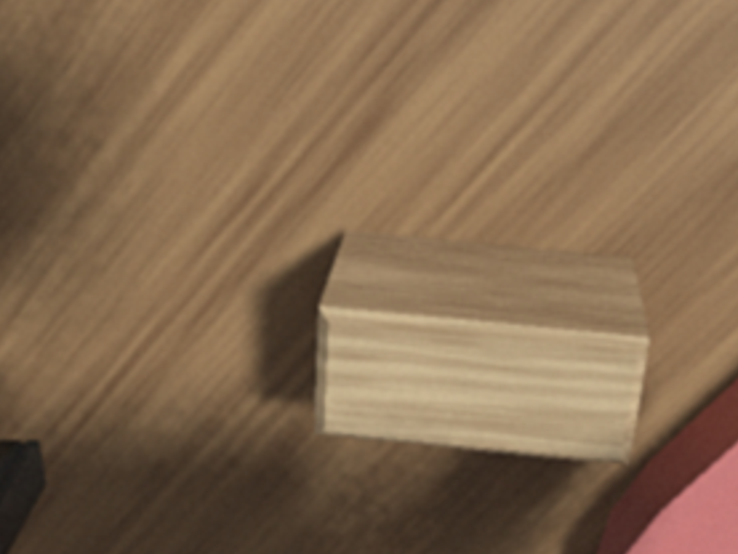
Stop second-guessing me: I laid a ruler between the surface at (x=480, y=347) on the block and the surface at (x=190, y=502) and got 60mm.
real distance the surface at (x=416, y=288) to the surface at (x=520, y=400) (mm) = 17
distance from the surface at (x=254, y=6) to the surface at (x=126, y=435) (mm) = 62
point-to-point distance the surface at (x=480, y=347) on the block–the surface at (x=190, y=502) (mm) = 60
